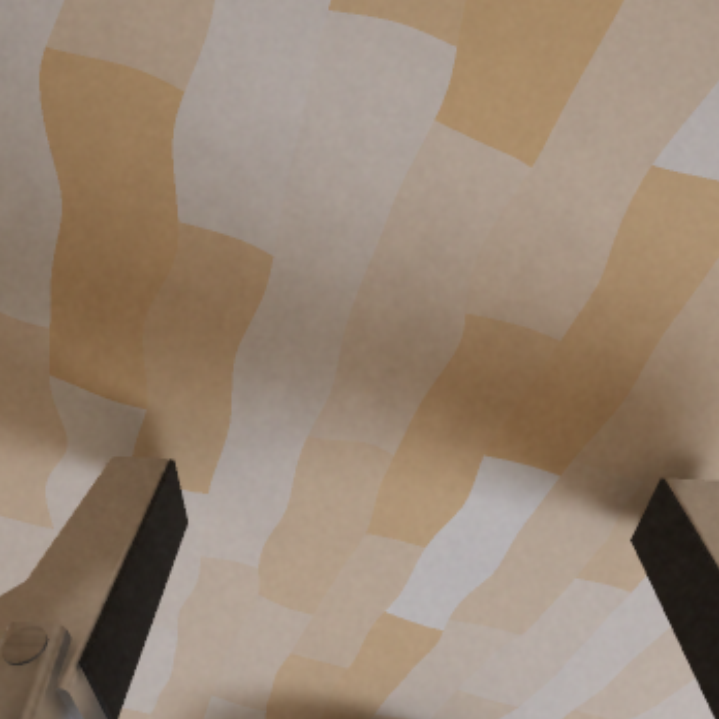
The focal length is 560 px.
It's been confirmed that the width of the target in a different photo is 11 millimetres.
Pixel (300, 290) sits 85 millimetres from the camera.
